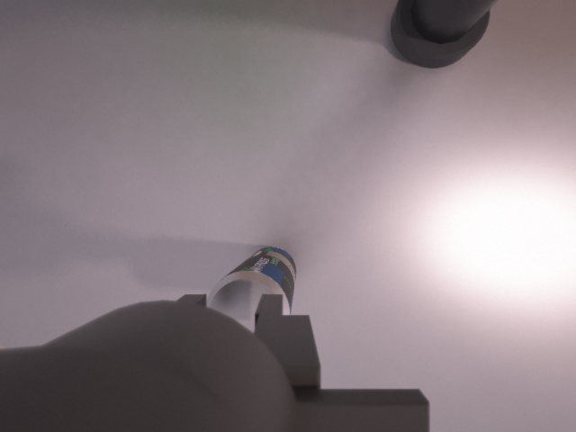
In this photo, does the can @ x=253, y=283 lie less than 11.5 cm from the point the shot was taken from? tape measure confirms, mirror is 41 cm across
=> No
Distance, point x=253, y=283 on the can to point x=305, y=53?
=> 25.5 cm
